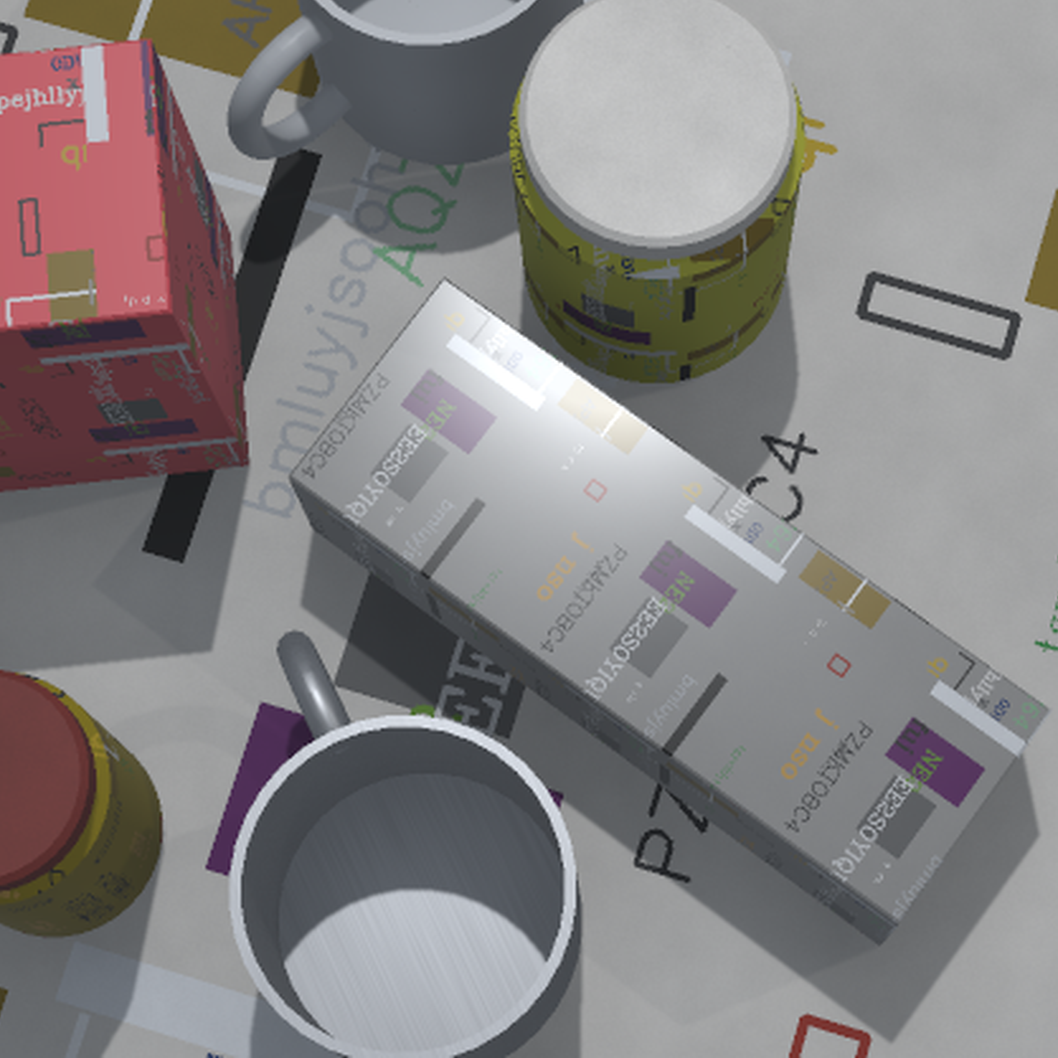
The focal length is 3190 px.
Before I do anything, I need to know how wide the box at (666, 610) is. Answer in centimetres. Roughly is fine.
That'd be about 8 centimetres.
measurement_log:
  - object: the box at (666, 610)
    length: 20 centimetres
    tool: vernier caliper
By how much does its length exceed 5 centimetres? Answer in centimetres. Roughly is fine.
Going by the figure you gave, it's 15 centimetres.
